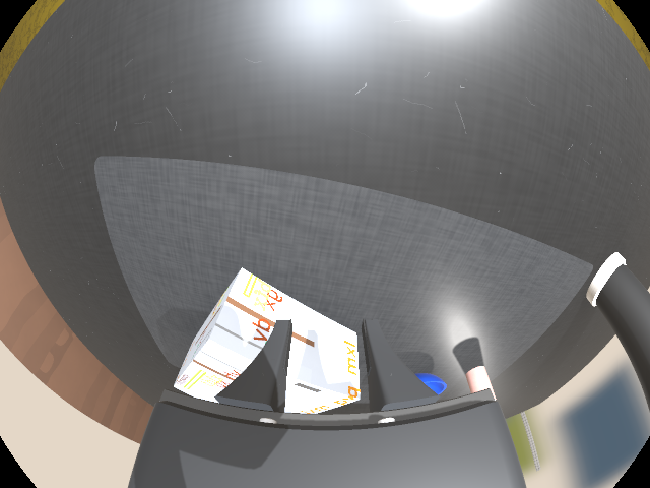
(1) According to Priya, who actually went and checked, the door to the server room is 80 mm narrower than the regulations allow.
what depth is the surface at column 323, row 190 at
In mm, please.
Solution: 136 mm
